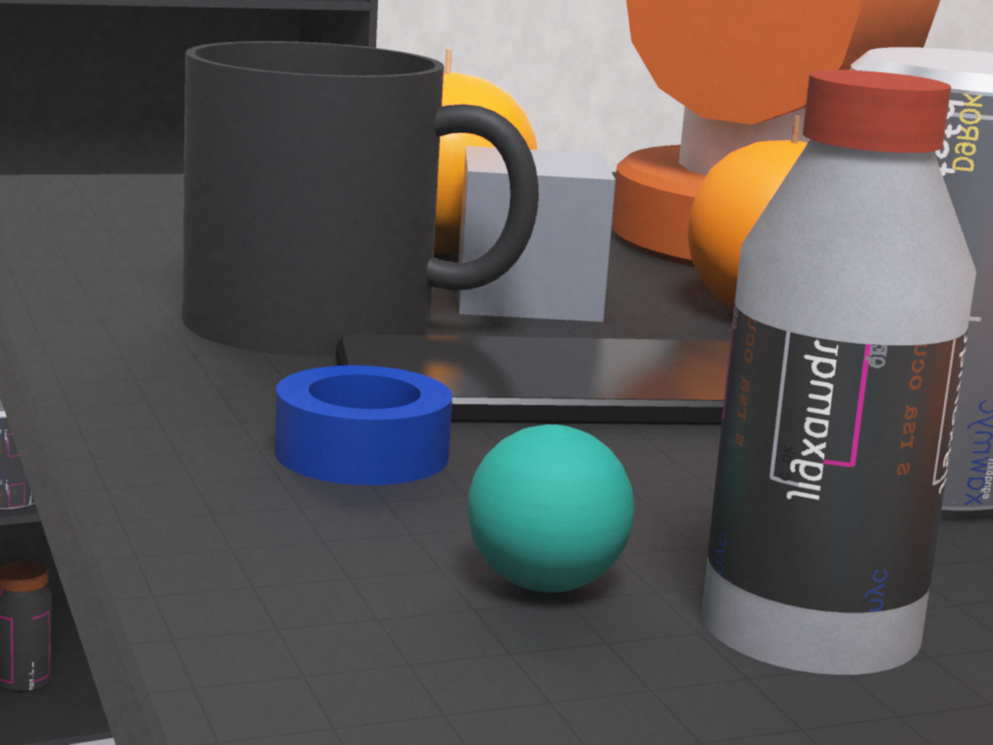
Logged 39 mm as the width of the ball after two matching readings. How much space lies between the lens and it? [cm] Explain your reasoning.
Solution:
Physical size ≈ 3.9 cm (from the question)
Opposite edges: (472, 482), (629, 534)
Size in the image = √((629 - 472)² + (534 - 482)²) = 165 px
Focal length ≈ 1770 px
Distance from the camera = focal length × physical size / size in the image = 1770 × 3.9 / 165 = 41.8 cm
